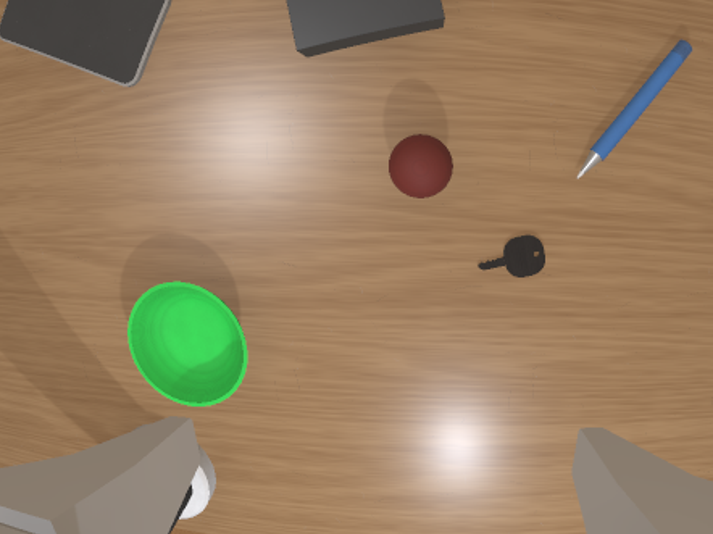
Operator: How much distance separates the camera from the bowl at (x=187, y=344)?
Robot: 39.1 centimetres.
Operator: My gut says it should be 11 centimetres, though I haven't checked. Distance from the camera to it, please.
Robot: 39.1 centimetres.
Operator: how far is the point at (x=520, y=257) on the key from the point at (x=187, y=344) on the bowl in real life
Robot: 25.1 centimetres.
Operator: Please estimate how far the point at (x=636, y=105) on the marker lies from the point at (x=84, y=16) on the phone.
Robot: 39.6 centimetres.
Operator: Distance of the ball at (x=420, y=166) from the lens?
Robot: 30.4 centimetres.
